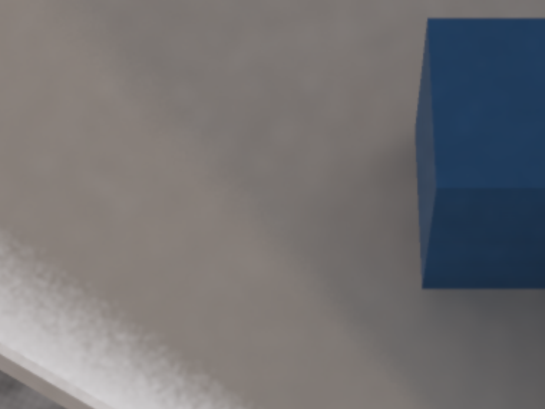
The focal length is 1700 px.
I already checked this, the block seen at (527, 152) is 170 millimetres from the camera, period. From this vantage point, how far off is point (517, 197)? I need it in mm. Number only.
169
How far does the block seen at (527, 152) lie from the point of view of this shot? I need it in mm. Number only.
170
